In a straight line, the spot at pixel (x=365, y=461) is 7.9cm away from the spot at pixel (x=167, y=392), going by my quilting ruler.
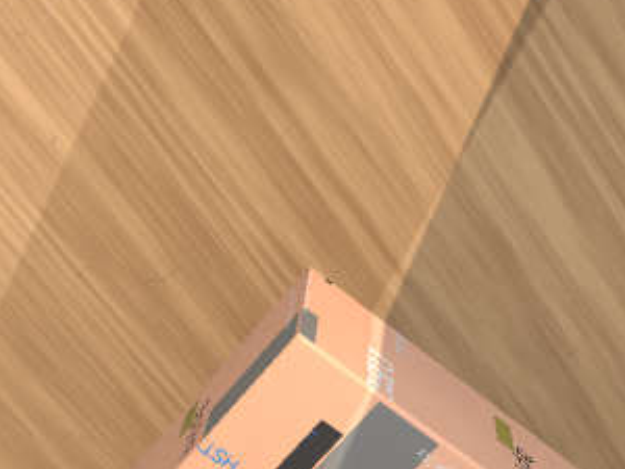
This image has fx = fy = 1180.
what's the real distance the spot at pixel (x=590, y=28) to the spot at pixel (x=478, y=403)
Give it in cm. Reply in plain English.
The segment joining the spot at pixel (x=590, y=28) and the spot at pixel (x=478, y=403) has a length of 11.6 cm.
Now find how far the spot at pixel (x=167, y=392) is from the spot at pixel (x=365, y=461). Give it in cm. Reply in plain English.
The distance from the spot at pixel (x=365, y=461) to the spot at pixel (x=167, y=392) is 7.9 cm.
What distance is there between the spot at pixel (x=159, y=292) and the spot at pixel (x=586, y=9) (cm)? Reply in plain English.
The spot at pixel (x=159, y=292) and the spot at pixel (x=586, y=9) are 14.9 cm apart.
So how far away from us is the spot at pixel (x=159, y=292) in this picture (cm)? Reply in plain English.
The range from the camera to the spot at pixel (x=159, y=292) is 36 cm.
